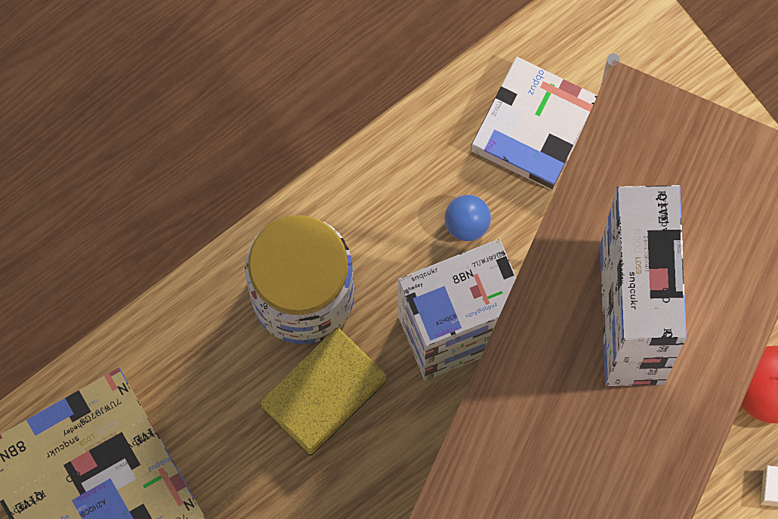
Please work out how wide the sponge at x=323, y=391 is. about 0.2 ft
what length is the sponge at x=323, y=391 about 0.3 ft
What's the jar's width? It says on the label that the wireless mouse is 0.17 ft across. about 0.3 ft
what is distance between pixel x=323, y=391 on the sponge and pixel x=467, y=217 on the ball about 0.6 ft
